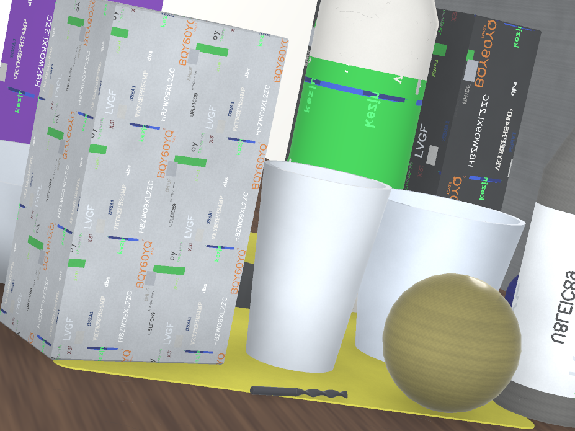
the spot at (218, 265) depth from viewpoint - 65.6 centimetres
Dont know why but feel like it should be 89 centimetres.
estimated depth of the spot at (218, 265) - 65.6 centimetres
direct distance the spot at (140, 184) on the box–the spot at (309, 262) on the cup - 9.9 centimetres
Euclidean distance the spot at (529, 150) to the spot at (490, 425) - 111.2 centimetres
